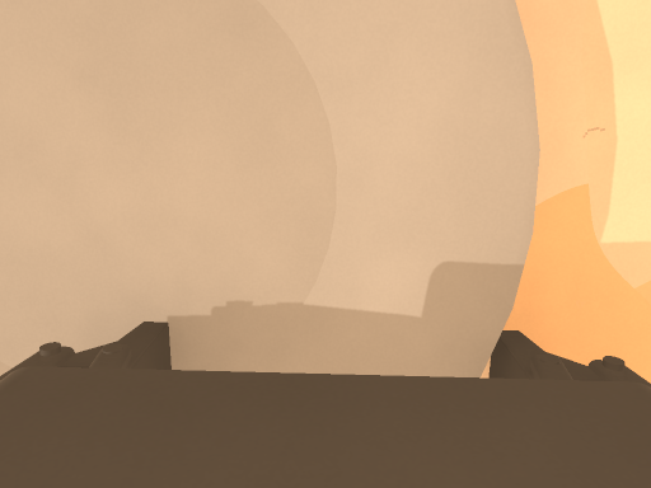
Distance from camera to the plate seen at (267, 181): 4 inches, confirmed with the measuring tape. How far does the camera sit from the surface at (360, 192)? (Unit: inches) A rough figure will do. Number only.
4

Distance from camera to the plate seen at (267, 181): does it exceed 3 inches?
yes

